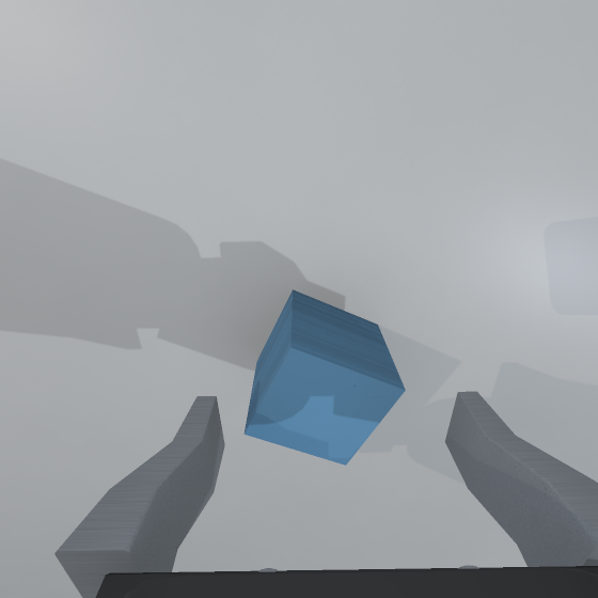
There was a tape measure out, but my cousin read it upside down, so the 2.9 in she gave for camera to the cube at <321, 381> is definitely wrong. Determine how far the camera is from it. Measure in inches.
Approximately 3.9 in.

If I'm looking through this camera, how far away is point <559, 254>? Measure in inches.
Approximately 4.8 in.

